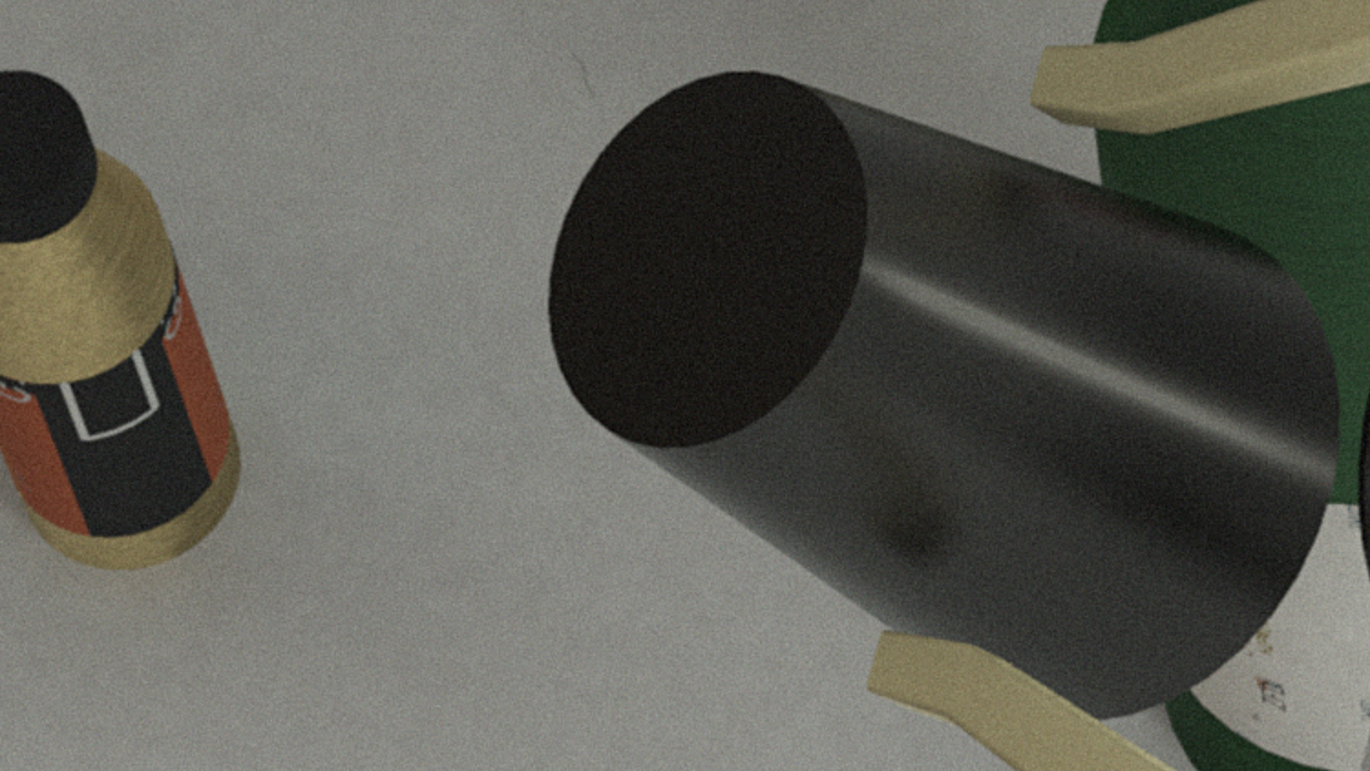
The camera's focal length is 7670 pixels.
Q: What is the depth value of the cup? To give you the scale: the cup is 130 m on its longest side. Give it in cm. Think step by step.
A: 130 m can't be right, so I'll go by the picture.
Actual size ≈ 12.8 cm
Endpoints: (566, 211), (1313, 541)
Apparent size = √((1313 - 566)² + (541 - 211)²) = 817 px
Distance from the camera = focal length × actual size / apparent size = 7670 × 12.8 / 817 = 120.2 cm
